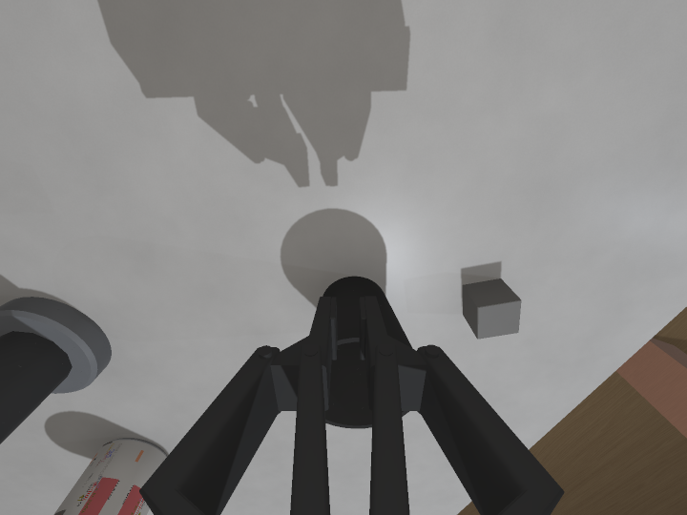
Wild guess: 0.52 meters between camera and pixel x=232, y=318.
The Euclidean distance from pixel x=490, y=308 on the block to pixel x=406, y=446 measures 0.22 meters.
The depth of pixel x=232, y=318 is 0.24 meters.
